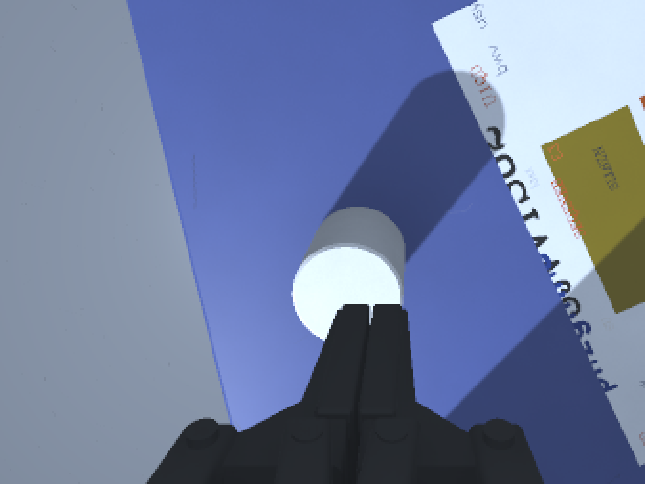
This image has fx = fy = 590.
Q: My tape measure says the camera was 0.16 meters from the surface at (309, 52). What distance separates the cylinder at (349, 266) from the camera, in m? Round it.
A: ~0.15 meters
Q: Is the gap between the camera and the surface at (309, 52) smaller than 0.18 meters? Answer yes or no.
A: yes
